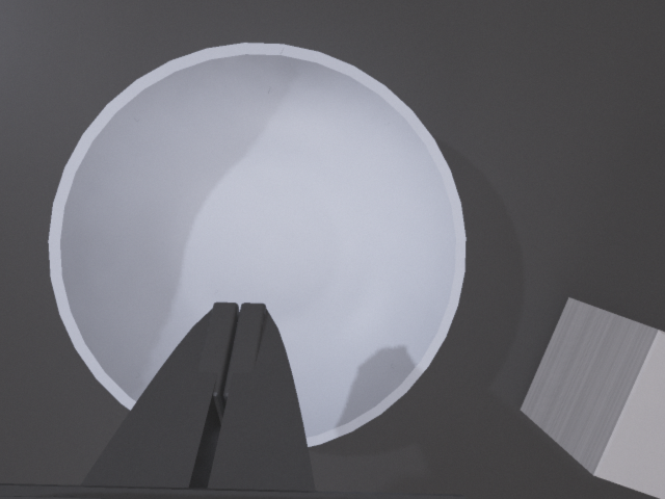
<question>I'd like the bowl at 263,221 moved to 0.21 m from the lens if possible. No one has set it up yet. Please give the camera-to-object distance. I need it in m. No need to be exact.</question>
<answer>about 0.17 m</answer>
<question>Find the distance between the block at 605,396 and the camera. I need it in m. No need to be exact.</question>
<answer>about 0.15 m</answer>
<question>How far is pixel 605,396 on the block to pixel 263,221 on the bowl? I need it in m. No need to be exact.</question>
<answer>about 0.12 m</answer>
